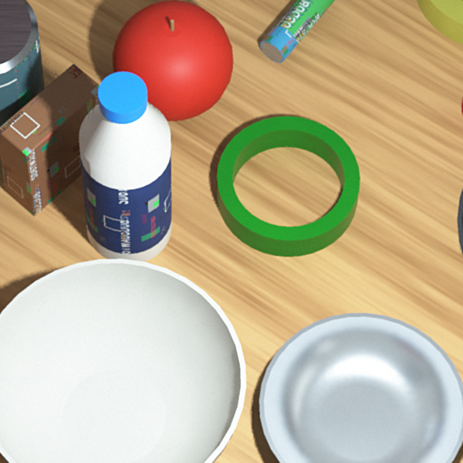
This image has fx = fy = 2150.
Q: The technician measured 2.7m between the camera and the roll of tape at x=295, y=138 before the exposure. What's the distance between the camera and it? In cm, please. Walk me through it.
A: Distance from the camera = 270.0 cm (as stated)
Answer: 270.0 cm
